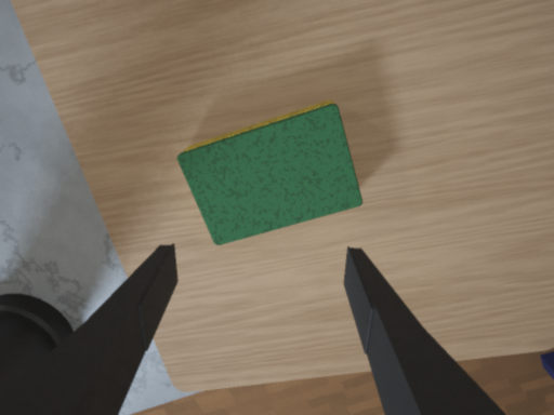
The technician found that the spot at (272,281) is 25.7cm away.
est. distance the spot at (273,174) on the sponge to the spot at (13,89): 16.3cm
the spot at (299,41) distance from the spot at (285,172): 7.2cm
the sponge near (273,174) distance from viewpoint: 20.3cm
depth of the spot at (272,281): 25.7cm
